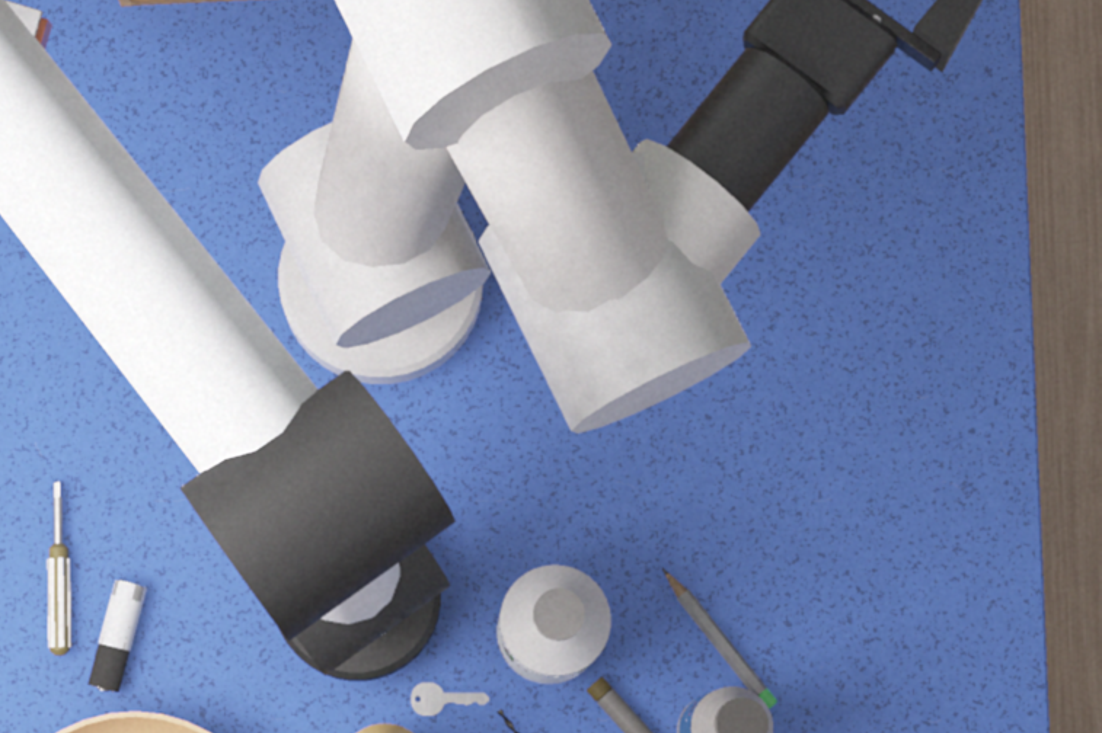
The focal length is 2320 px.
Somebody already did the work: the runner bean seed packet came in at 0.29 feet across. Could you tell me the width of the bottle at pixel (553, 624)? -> Around 0.2 feet.
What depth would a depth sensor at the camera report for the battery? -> Around 4.9 feet.
